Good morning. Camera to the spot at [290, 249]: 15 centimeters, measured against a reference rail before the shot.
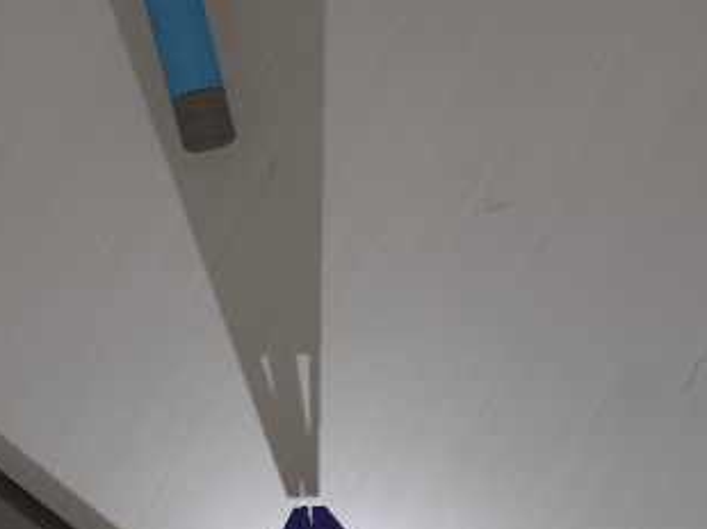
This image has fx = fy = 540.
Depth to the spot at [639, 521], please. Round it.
roughly 17 centimeters

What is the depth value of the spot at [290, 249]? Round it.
15 centimeters

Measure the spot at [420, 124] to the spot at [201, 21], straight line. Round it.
roughly 6 centimeters

